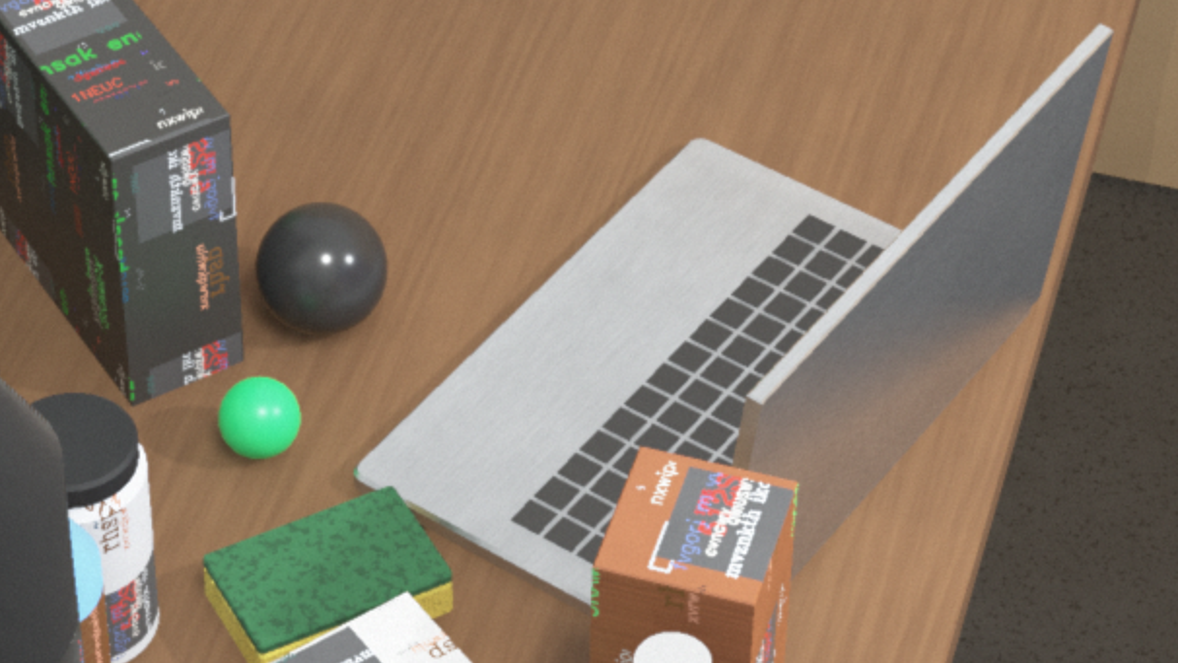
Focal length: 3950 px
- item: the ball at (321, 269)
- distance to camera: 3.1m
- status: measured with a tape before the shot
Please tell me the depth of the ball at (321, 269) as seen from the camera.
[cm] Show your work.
Distance from the camera ~ 310.0 cm, as given
Answer: 310.0 cm
